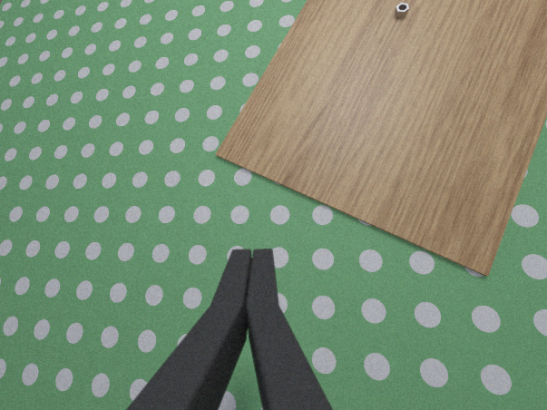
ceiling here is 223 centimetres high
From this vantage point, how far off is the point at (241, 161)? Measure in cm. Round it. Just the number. 20
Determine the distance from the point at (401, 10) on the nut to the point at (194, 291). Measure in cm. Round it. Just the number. 29
